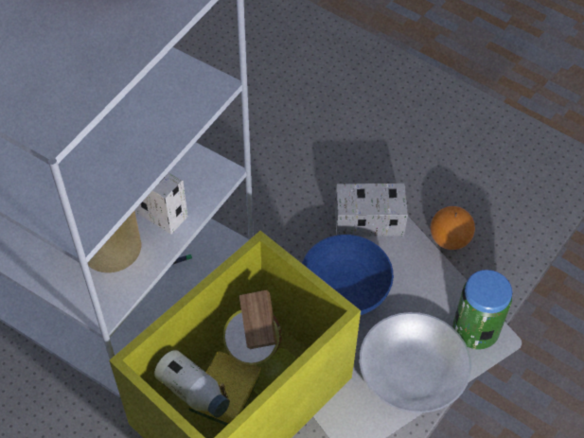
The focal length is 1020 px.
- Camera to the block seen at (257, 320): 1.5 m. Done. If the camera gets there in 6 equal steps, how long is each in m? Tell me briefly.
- That comes to 0.25 m.
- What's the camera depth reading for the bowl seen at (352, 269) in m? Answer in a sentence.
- The distance between the lens and the bowl seen at (352, 269) is 1.76 m.
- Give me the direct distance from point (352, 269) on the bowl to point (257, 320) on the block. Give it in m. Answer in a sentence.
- The distance from point (352, 269) on the bowl to point (257, 320) on the block is 0.31 m.
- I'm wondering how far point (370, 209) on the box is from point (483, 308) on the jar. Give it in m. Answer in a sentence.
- The direct distance between point (483, 308) on the jar and point (370, 209) on the box works out to 0.29 m.
